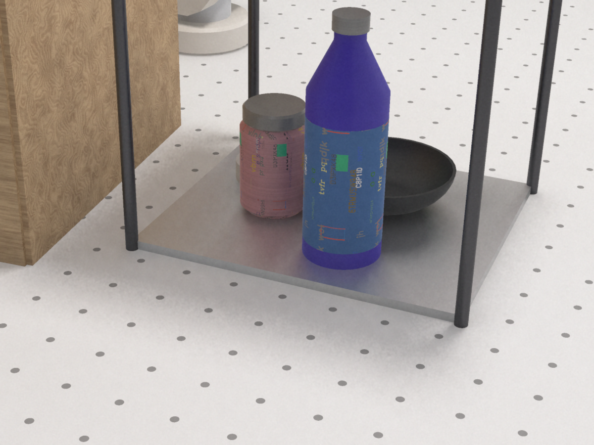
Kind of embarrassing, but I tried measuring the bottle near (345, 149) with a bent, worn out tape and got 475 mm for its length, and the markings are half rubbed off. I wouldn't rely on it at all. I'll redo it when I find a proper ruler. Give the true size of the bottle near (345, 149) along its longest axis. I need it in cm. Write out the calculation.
Depth: about 92.7 cm
Opposite edges: (343, 269), (350, 7)
Apparent span = sqrt((350 - 343)^2 + (269 - 7)^2) = 262 px
Focal length: about 1150 px
Real span = depth * apparent span / focal length = 92.7 * 262 / 1150 = 21.1 cm
